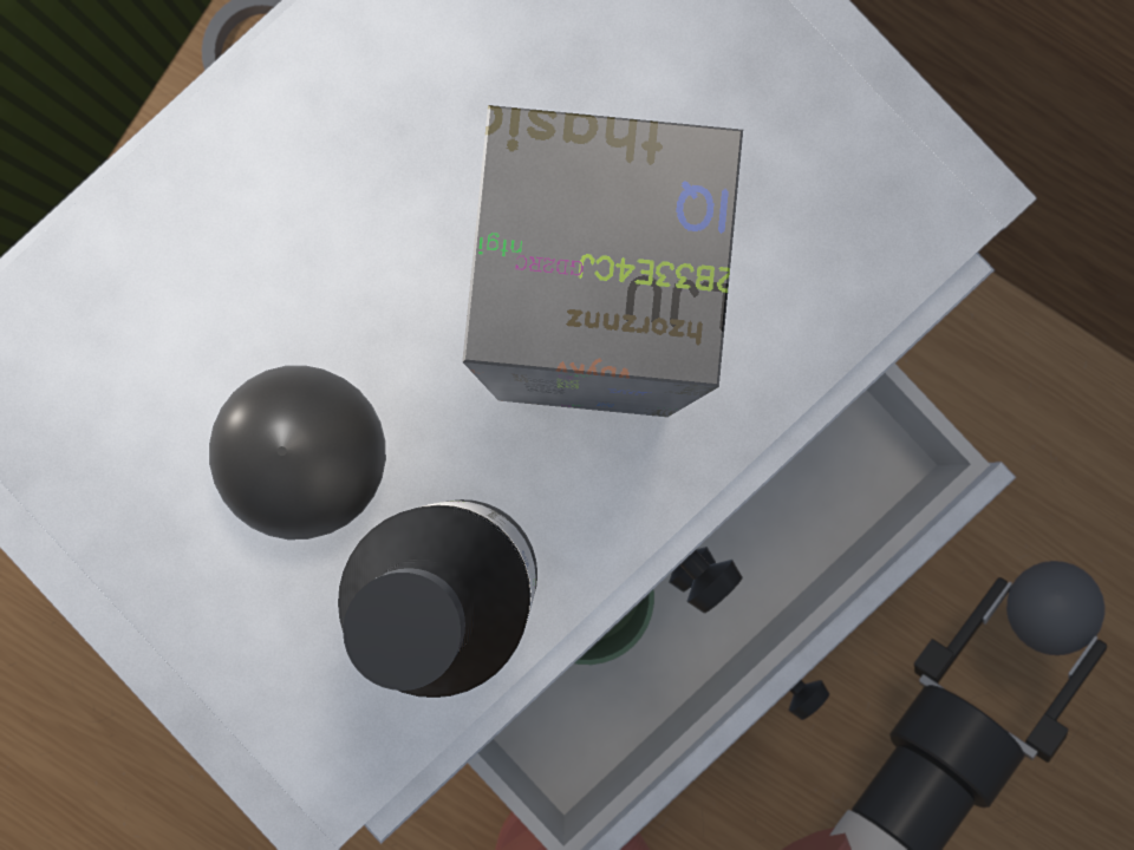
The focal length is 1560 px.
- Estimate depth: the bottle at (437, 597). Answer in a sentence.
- The distance from the camera to the bottle at (437, 597) is 40 cm.
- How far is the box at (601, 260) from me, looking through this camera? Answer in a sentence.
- Measured from the camera, the box at (601, 260) is 42 cm away.
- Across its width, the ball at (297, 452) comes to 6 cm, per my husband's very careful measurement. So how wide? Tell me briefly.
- The width of the ball at (297, 452) is 6 cm.
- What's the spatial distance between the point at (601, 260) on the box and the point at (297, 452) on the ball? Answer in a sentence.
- The straight-line distance between the point at (601, 260) on the box and the point at (297, 452) on the ball is 18 cm.
